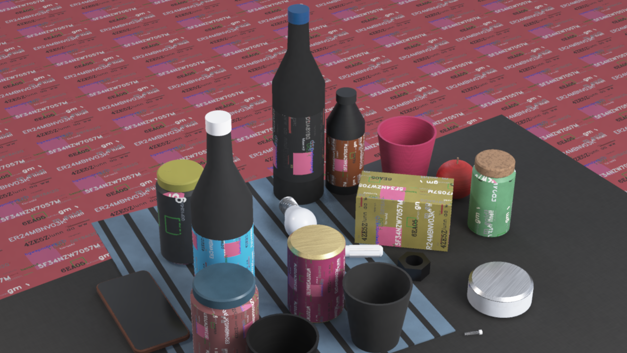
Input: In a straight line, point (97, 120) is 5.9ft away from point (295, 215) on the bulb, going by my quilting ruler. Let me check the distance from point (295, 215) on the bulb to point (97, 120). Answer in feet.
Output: 5.9ft
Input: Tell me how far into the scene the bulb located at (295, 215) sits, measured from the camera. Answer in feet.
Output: ~4.5ft
